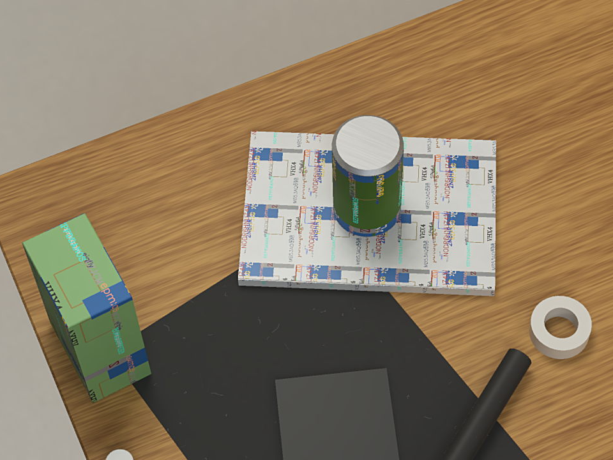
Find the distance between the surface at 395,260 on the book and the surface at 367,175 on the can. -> 0.12m.
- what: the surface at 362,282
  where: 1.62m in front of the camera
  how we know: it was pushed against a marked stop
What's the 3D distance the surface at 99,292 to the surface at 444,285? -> 0.35m.
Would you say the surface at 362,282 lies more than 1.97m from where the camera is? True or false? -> False.
